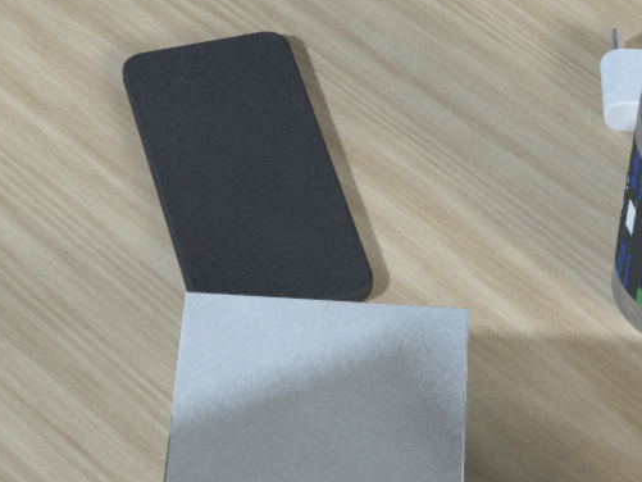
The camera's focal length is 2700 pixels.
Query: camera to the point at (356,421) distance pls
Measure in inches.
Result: approx. 36.8 in
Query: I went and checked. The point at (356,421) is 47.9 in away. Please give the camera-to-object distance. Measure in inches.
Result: 47.9 in
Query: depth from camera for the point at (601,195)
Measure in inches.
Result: approx. 57.4 in
